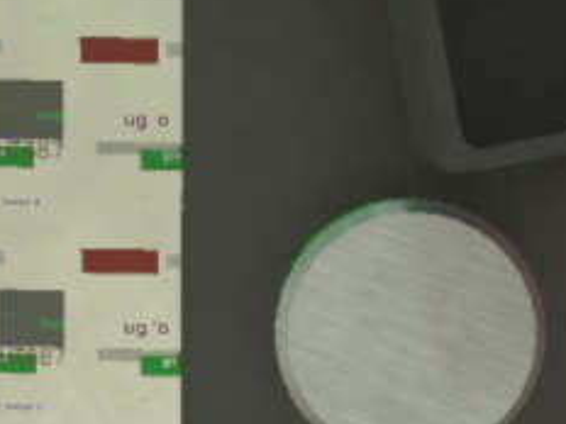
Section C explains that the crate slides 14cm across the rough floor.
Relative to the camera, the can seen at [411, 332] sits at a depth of 28cm.
